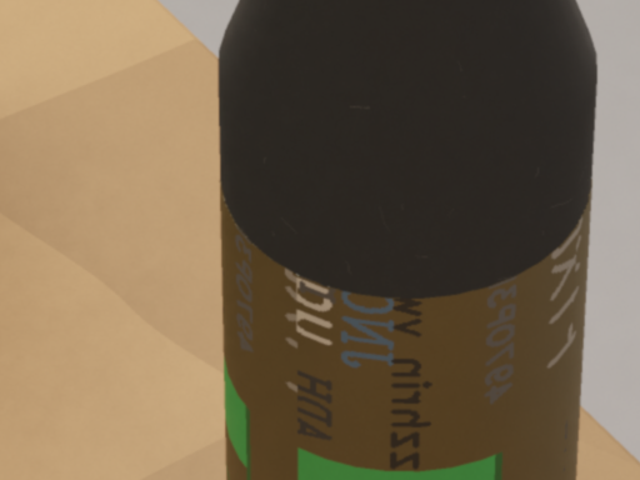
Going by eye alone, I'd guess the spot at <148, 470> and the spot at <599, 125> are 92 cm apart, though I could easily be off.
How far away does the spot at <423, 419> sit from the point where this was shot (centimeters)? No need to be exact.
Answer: 72 cm
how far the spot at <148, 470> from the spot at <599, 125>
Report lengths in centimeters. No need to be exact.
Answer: 110 cm
